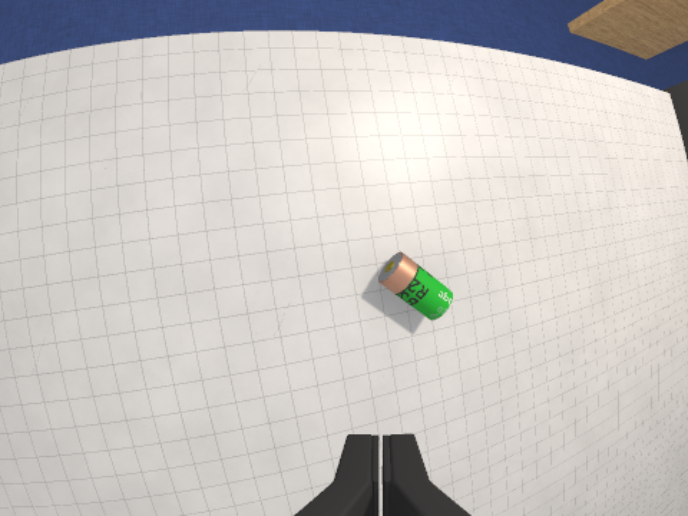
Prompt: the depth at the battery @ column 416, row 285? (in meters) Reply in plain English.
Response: Estimated at 0.351 metres.

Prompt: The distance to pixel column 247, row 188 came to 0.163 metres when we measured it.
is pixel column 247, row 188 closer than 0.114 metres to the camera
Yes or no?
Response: No

